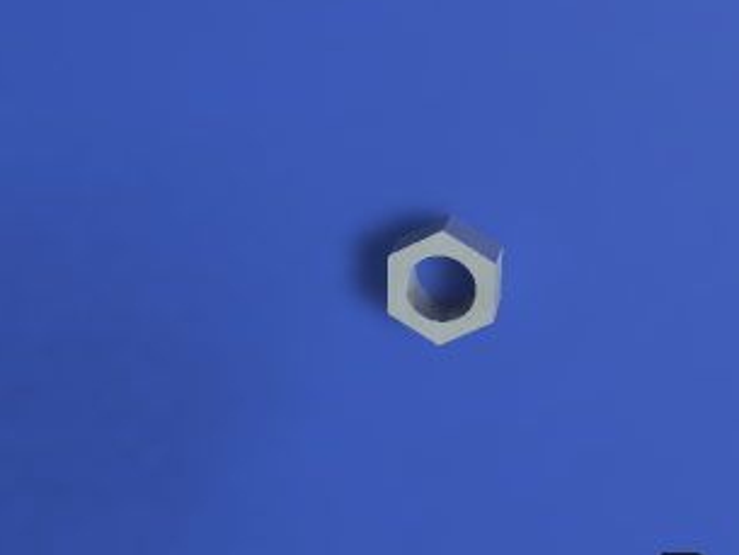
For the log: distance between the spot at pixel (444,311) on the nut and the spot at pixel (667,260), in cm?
4
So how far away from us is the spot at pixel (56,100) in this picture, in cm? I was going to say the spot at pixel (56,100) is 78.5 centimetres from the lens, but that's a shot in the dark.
23.3
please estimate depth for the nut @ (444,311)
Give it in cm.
22.6
